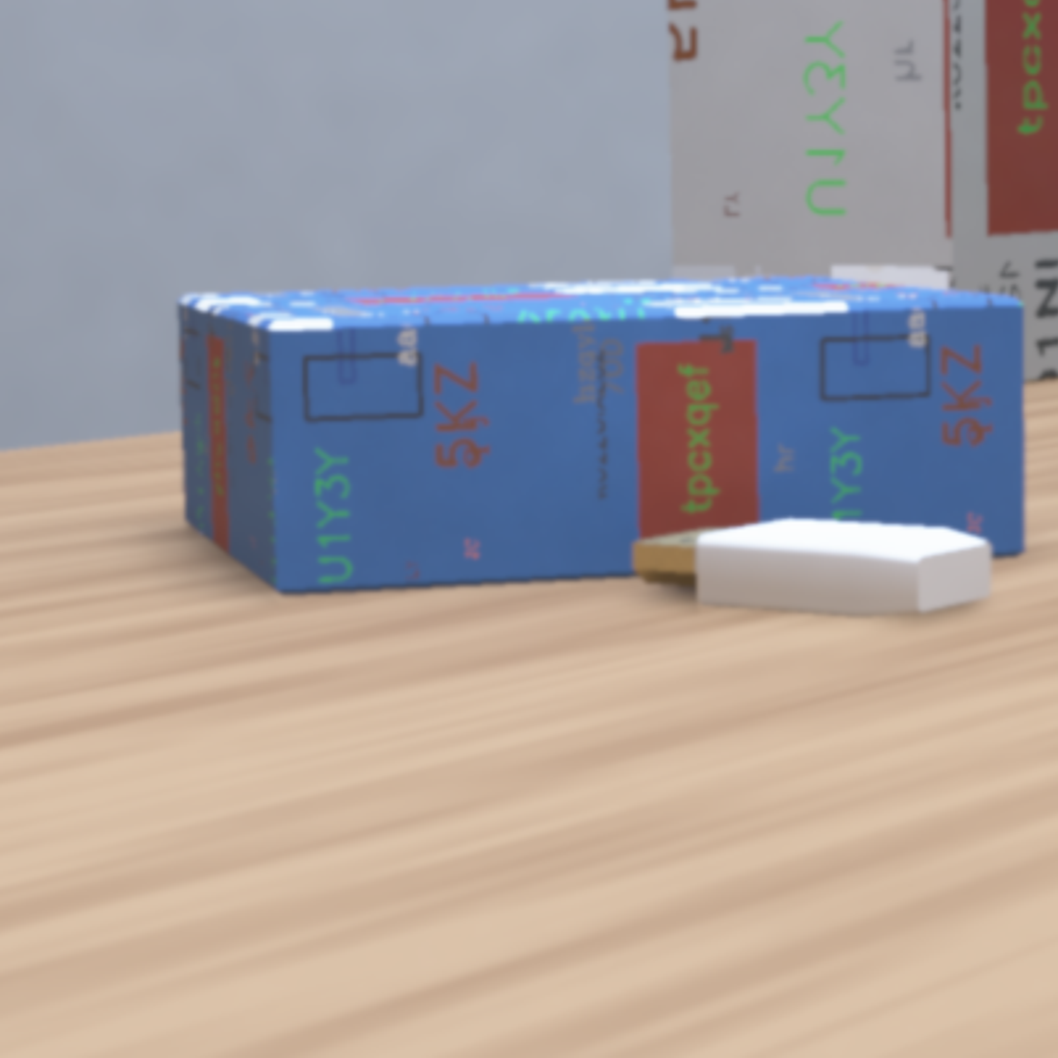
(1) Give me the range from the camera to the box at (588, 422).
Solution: It's 36.1 centimeters away.
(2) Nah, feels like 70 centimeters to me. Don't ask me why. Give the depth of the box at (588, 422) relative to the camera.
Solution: Looks like 36.1 centimeters.
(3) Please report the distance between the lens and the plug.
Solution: The camera is 33.1 centimeters from the plug.
